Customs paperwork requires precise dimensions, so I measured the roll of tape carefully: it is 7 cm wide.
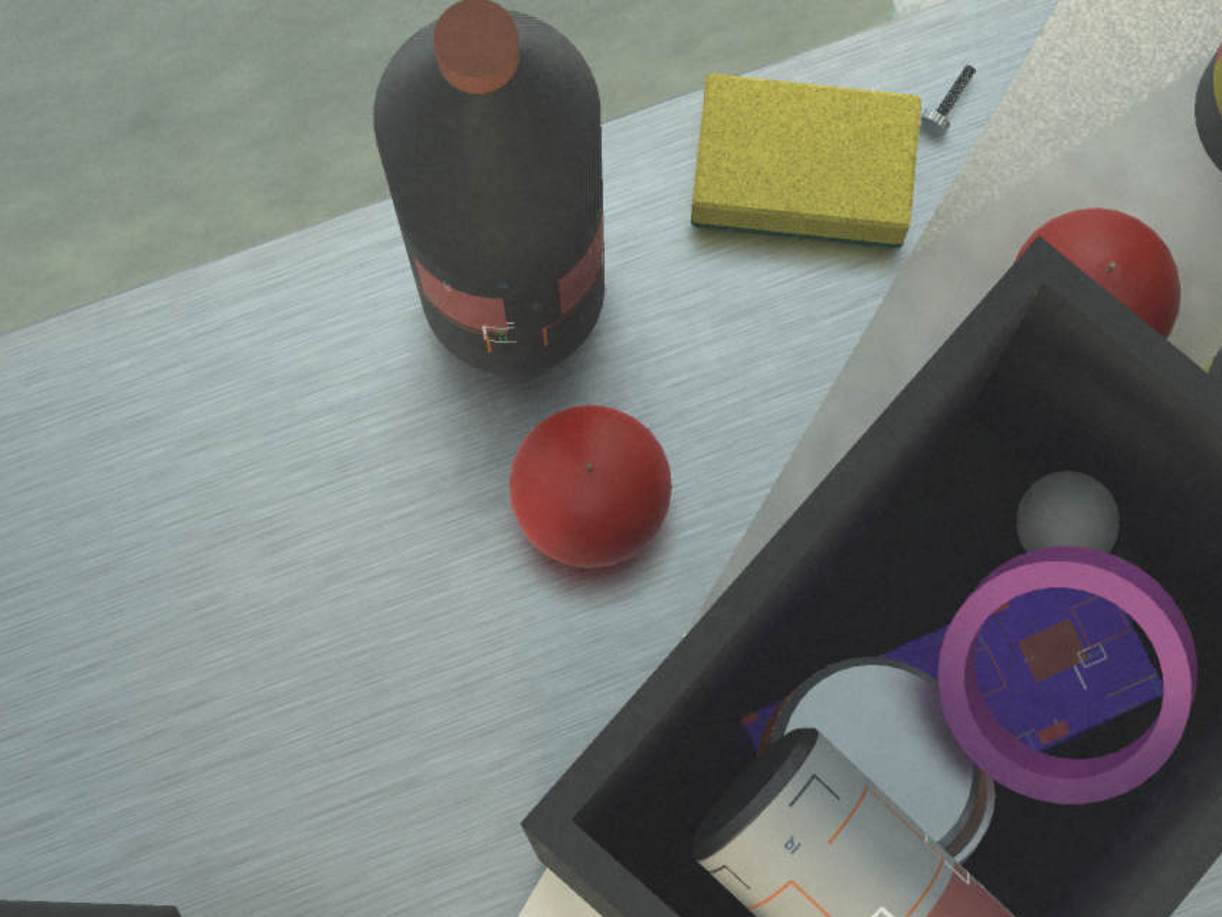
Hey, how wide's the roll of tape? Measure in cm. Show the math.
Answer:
True span = 7.0 cm (as stated)
Answer: 7.0 cm
